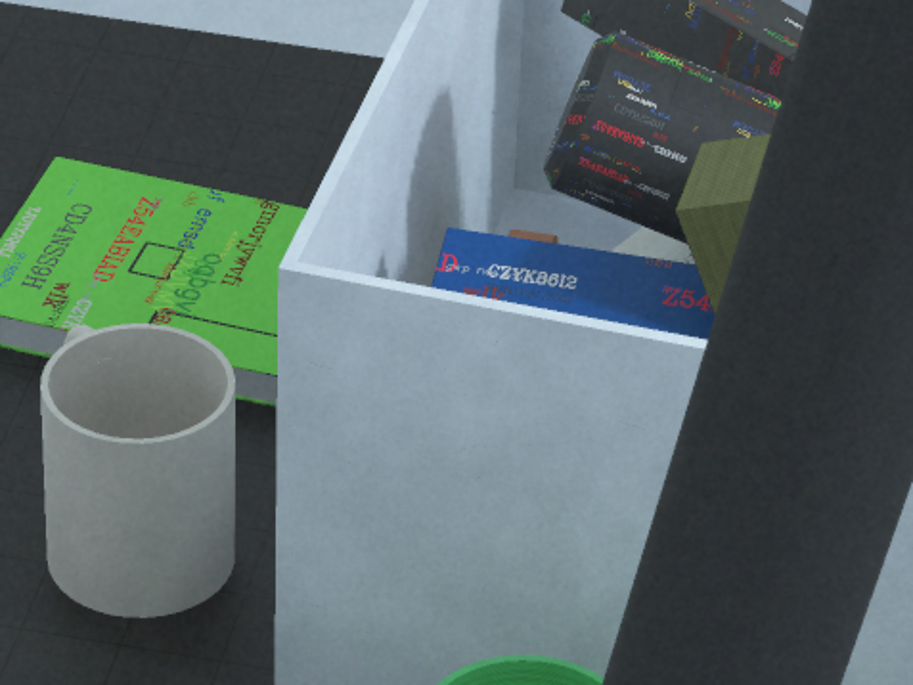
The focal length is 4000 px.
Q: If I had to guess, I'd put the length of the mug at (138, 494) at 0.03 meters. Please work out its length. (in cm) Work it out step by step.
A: Distance: about 166.7 cm
Opposite edges: (137, 324), (137, 617)
Size in the image = 617 - 324 = 293 px
Physical size = distance * size in the image / focal length = 166.7 * 293 / 4000 = 12.2 cm
